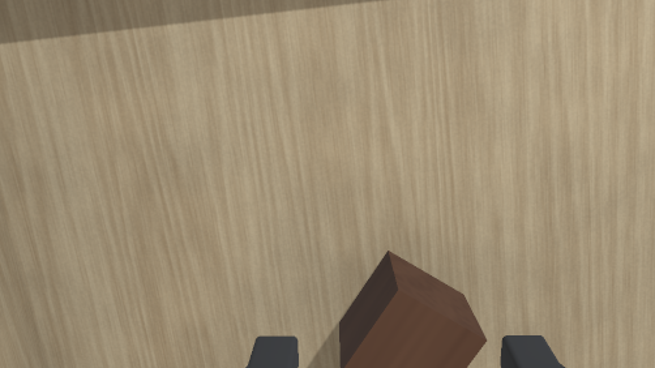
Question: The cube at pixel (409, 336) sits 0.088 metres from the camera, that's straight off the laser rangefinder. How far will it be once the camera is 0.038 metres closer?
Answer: Going by the figure you gave, it's 0.05 metres.

